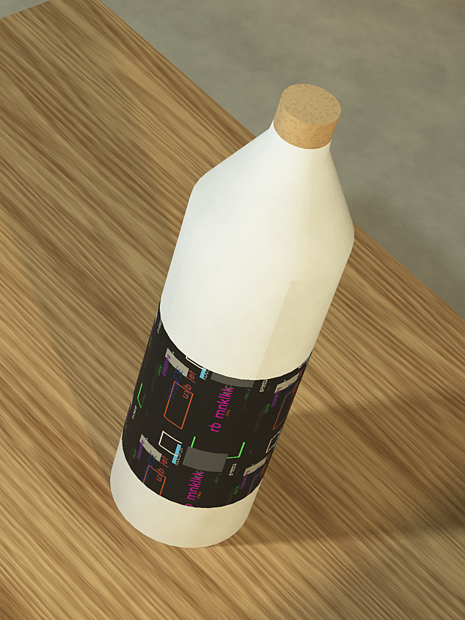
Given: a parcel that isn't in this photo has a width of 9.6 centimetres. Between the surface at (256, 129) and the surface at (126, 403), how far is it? 119.3 centimetres.
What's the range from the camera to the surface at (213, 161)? 129.4 centimetres.
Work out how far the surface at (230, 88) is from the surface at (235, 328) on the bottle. 143.2 centimetres.
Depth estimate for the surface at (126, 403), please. 112 centimetres.
